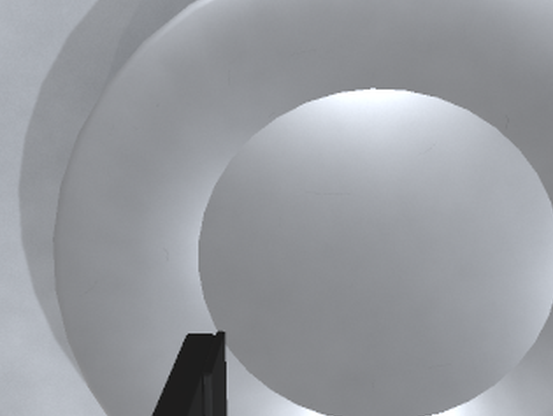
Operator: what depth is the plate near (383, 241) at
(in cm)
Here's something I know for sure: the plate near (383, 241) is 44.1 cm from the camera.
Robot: 44.1 cm
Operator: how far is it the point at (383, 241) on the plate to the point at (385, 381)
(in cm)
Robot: 8.3 cm
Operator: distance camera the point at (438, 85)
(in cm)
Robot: 40.6 cm
